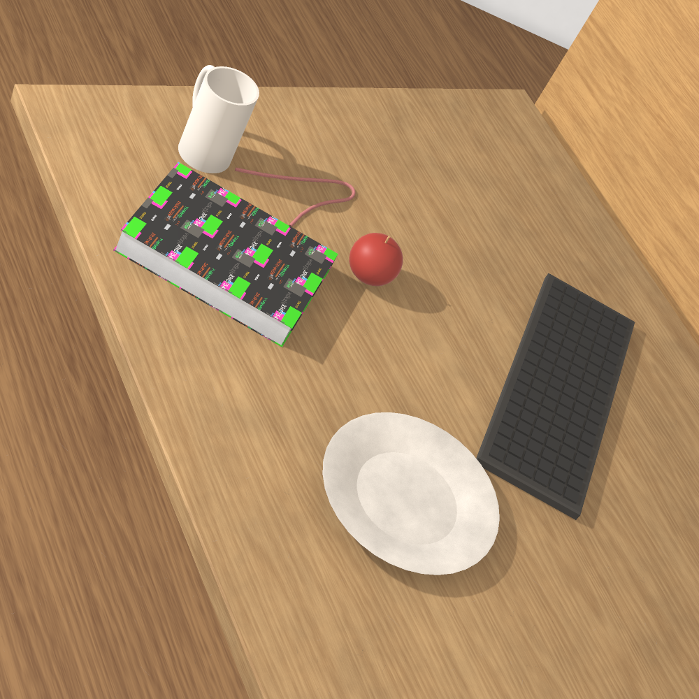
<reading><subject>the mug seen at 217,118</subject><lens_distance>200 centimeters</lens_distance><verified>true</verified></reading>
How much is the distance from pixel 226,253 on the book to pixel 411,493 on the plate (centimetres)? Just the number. 44
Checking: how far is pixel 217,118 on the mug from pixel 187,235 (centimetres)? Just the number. 21
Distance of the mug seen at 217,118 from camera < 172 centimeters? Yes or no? no
